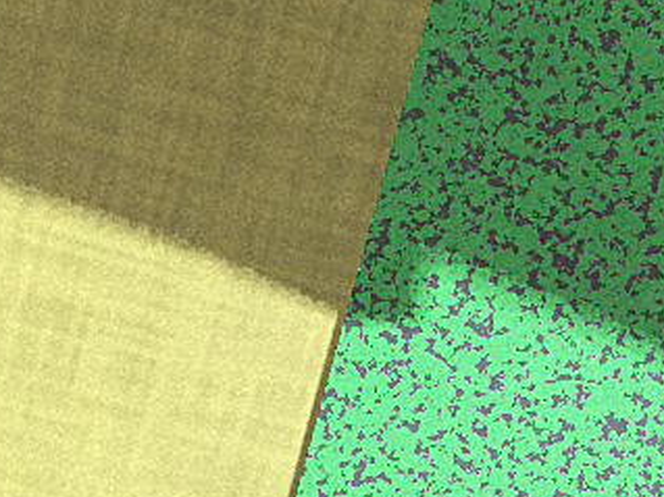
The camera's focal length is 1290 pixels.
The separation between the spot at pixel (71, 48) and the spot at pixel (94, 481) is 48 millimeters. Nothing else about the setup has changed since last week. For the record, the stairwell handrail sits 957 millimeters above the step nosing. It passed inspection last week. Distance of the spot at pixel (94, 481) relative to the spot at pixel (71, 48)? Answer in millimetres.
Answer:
48 millimeters
